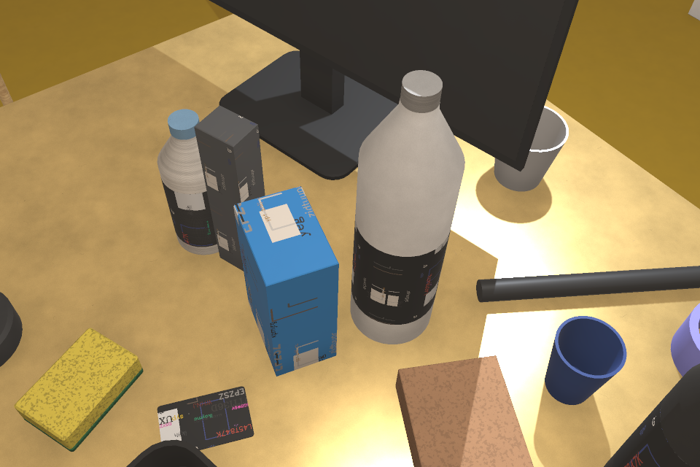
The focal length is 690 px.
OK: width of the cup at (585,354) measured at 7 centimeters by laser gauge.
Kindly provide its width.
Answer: 7 centimeters
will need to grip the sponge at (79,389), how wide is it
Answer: 8 centimeters
